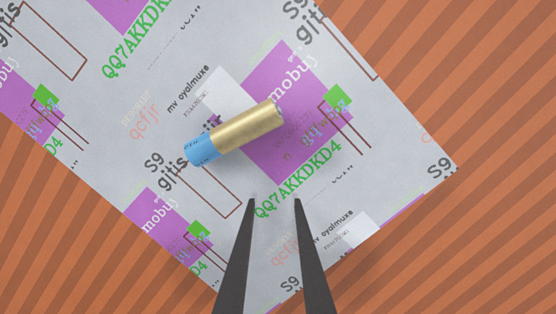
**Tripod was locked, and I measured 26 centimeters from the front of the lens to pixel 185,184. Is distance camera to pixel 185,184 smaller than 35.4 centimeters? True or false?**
true

